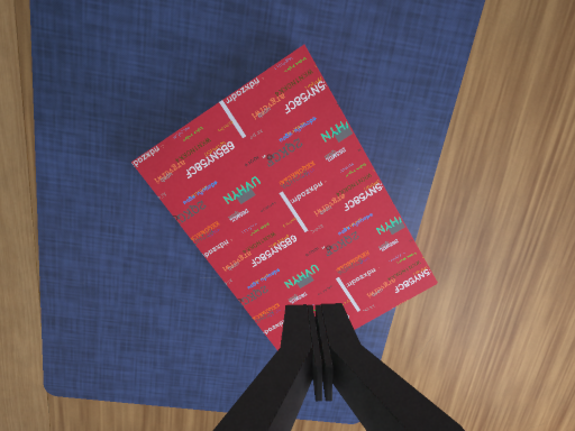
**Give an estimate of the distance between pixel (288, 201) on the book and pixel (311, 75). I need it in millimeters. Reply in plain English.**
The segment joining pixel (288, 201) on the book and pixel (311, 75) has a length of 82 millimetres.

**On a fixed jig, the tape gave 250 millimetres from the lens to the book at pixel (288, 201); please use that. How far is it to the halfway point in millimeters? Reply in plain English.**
That comes to 125 millimetres.

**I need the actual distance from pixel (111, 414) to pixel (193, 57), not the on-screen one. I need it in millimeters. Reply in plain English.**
The segment joining pixel (111, 414) and pixel (193, 57) has a length of 321 millimetres.

